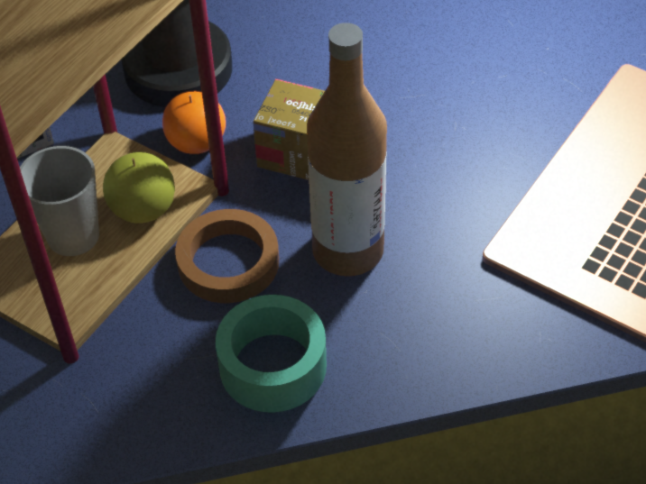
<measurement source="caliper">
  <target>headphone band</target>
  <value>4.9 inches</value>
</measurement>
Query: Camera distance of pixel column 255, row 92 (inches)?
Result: approximately 59.3 inches
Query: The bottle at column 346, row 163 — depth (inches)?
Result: approximately 47.2 inches
